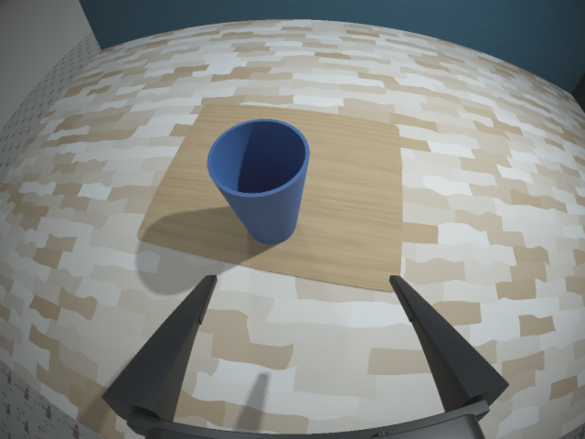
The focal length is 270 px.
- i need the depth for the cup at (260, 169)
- 254 millimetres
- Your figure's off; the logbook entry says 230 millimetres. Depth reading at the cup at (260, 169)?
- 230 millimetres
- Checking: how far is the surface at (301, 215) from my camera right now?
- 266 millimetres
